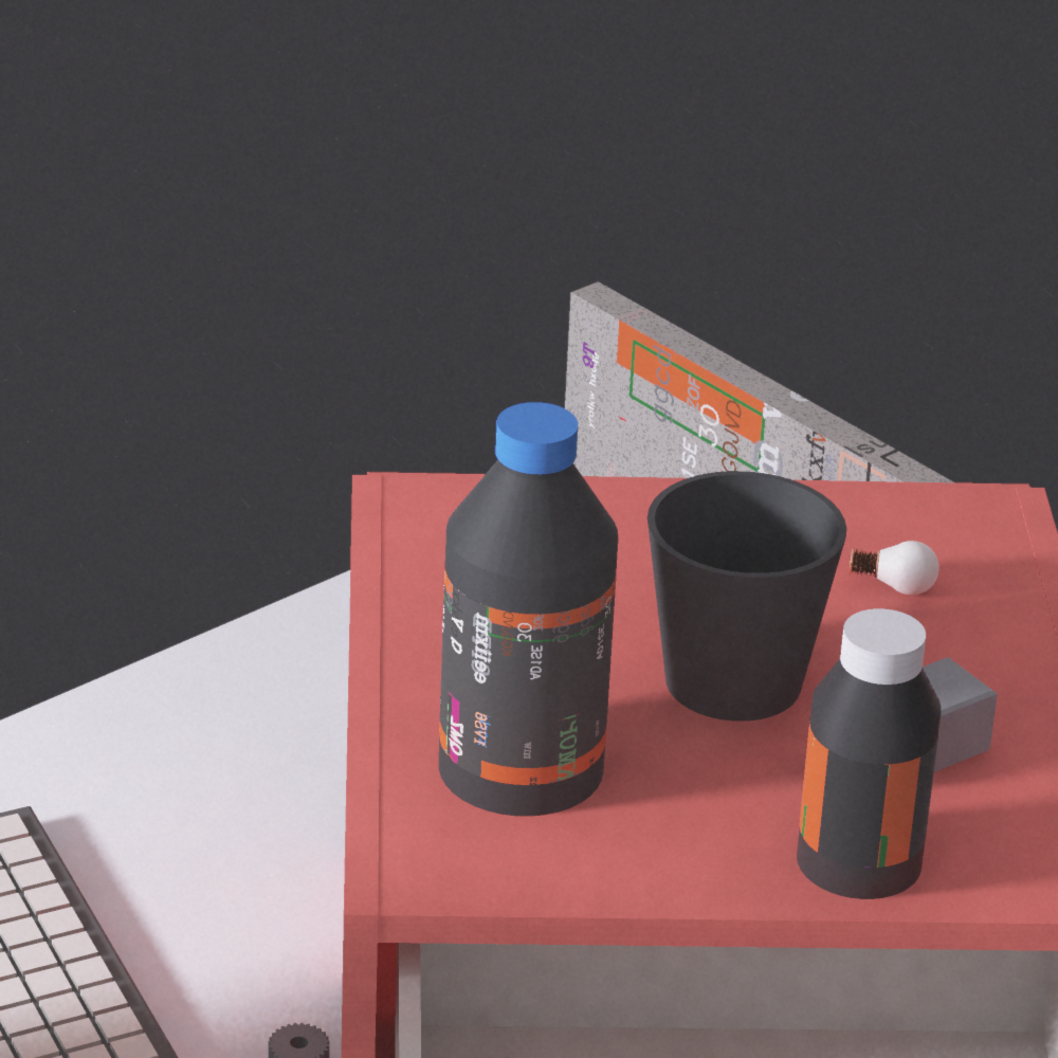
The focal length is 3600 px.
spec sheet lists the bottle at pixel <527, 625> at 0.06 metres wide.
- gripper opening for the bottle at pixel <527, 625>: 0.06 metres
